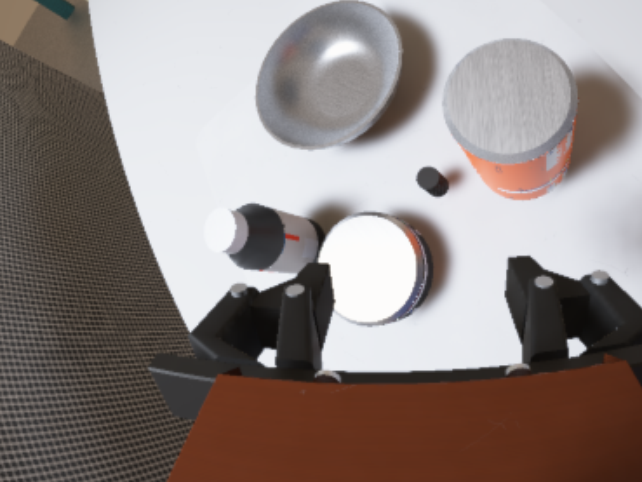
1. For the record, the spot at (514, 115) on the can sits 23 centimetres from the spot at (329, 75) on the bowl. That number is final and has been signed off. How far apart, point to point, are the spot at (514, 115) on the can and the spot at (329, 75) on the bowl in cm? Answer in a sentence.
Measured in 3D, the distance from the spot at (514, 115) on the can to the spot at (329, 75) on the bowl is 23 centimetres.
